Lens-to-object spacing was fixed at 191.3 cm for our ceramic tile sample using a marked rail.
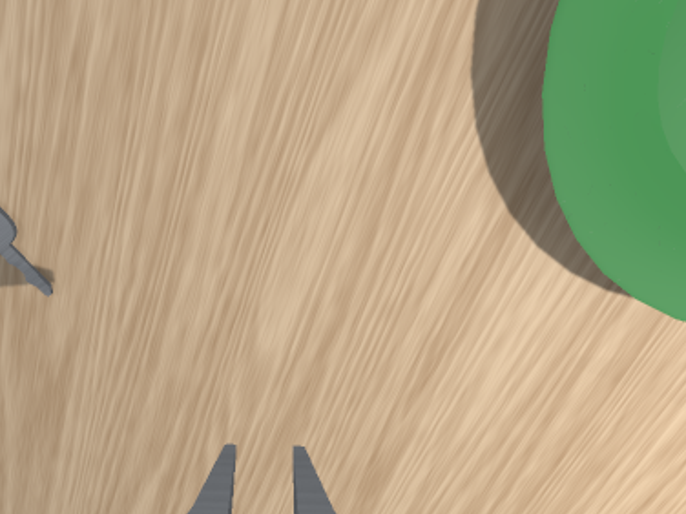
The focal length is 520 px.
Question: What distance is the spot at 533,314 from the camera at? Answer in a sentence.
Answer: The spot at 533,314 sits 24 cm from the camera.

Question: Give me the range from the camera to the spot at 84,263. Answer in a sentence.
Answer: The depth of the spot at 84,263 is 20.9 cm.

